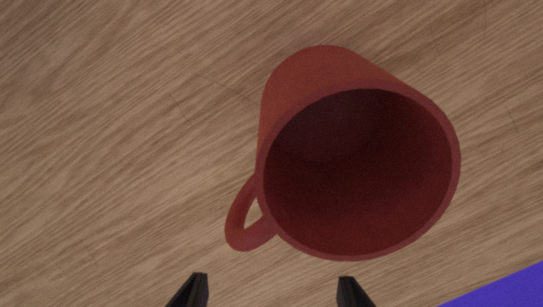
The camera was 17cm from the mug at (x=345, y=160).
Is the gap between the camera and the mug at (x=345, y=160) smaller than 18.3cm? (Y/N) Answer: Y
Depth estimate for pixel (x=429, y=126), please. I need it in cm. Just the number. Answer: 10.7
